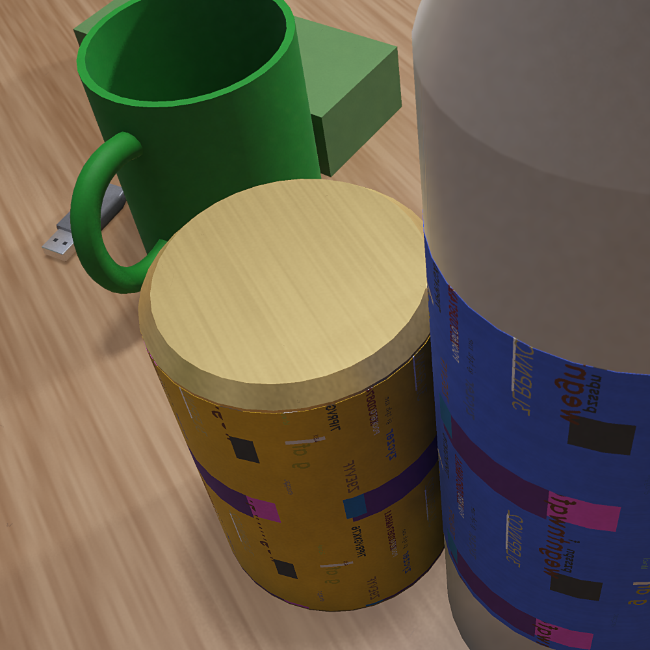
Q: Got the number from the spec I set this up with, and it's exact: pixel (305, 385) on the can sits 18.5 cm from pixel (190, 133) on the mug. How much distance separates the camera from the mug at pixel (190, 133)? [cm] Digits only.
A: 40.9
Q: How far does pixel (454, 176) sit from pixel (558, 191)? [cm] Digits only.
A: 2.6
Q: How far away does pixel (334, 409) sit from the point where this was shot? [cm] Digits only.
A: 26.5
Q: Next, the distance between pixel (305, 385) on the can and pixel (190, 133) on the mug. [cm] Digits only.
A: 18.5
